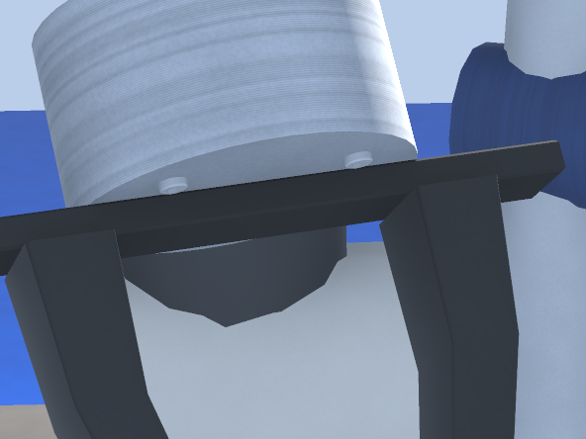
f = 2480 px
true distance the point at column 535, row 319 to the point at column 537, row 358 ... 1.4 cm
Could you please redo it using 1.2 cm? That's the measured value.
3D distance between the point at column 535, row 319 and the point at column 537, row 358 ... 1.2 cm
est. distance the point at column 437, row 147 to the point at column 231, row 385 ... 361.3 cm
